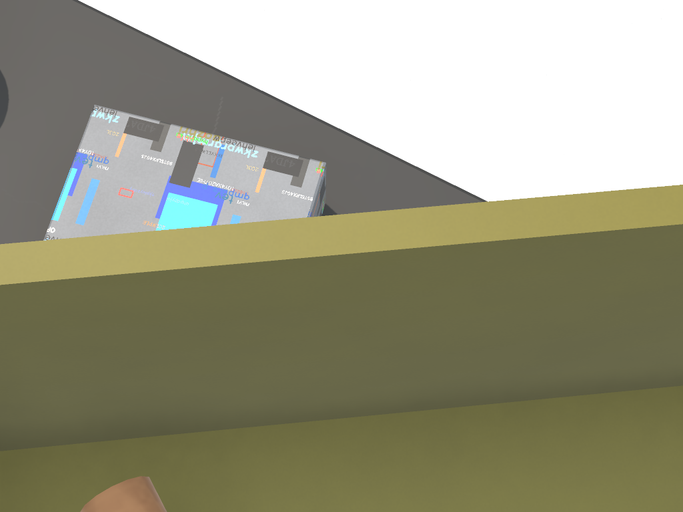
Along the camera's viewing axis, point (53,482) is 43 cm out.
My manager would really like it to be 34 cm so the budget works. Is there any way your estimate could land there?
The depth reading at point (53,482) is 43 cm.
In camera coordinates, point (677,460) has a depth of 43 cm.
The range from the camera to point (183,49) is 143 cm.
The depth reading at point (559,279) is 31 cm.
